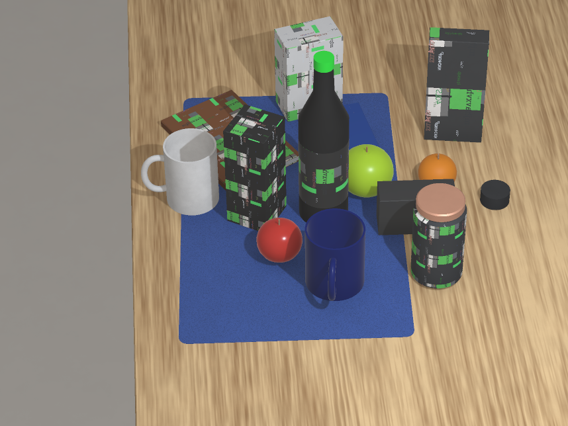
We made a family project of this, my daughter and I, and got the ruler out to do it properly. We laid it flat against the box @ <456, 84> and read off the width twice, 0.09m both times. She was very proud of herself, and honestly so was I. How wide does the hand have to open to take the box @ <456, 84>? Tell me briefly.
0.09m
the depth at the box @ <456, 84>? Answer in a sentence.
It's 2.78m away.
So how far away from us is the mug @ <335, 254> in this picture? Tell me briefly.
Depth: 2.53m.
